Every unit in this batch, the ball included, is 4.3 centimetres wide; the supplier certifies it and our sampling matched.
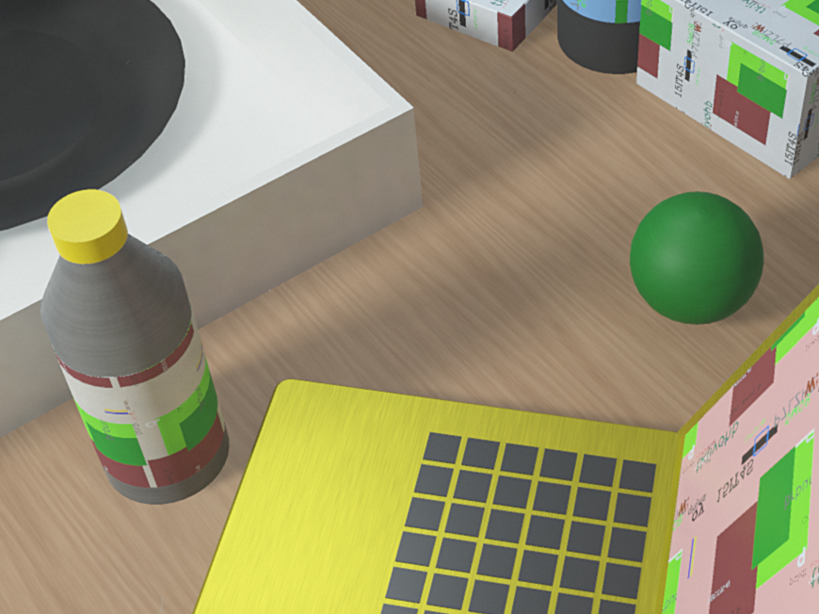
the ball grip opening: 4.3 centimetres.
